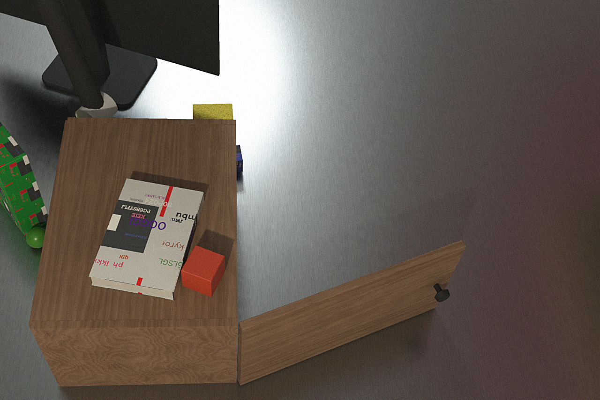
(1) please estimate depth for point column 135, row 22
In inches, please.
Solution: 58.2
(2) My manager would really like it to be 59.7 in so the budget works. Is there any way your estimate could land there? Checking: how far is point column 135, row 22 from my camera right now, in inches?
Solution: 58.2
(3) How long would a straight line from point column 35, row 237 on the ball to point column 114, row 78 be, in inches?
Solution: 17.7
